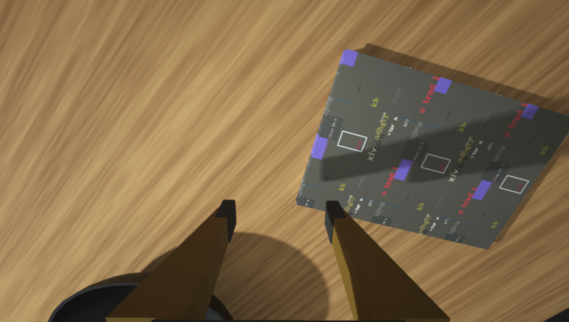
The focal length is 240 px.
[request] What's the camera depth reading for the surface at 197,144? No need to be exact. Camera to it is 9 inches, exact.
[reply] 9 inches
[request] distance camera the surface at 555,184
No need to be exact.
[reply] 10 inches
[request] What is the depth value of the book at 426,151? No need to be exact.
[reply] 9 inches
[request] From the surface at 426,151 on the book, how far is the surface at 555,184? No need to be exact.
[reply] 6 inches
